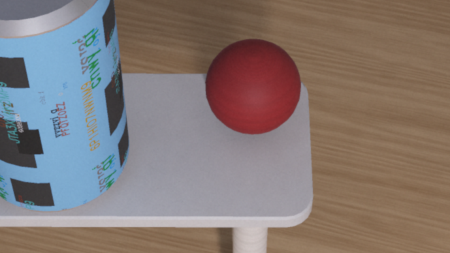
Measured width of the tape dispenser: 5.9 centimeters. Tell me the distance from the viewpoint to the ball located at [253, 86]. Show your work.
Physical size ≈ 4.2 cm
Opposite edges: (205, 86), (300, 86)
Size in the image = 300 - 205 = 95 px
Focal length ≈ 1170 px
Depth = focal length × physical size / size in the image = 1170 × 4.2 / 95 = 51.7 cm
